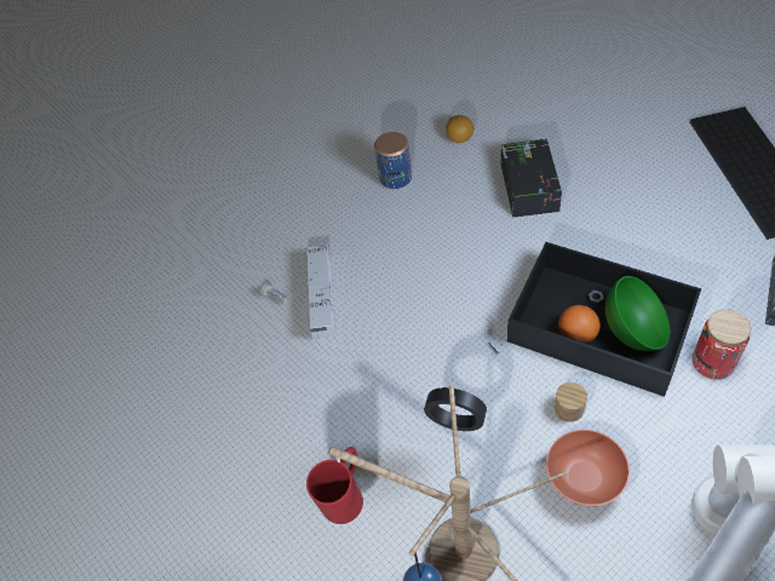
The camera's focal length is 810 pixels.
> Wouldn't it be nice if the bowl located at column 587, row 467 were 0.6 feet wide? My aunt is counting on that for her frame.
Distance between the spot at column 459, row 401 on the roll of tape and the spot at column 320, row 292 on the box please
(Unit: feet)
1.5 feet.
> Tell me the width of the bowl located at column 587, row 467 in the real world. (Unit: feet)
0.4 feet.
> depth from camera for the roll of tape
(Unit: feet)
4.1 feet.
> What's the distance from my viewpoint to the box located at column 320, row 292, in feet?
5.3 feet.
